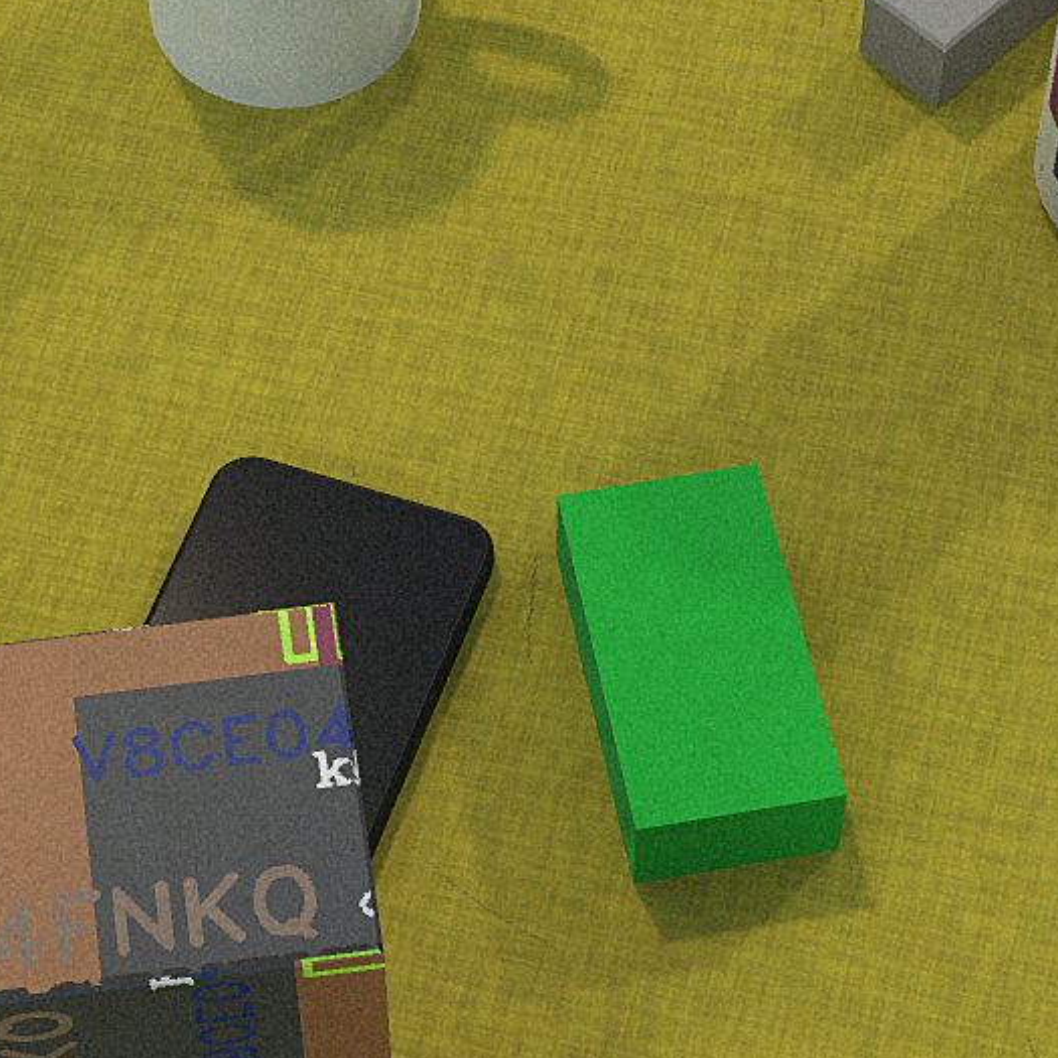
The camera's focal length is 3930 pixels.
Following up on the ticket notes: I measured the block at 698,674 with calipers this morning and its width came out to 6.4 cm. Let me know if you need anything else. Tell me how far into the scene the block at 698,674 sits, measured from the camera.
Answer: Around 113.1 cm
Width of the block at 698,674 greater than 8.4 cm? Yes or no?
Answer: No
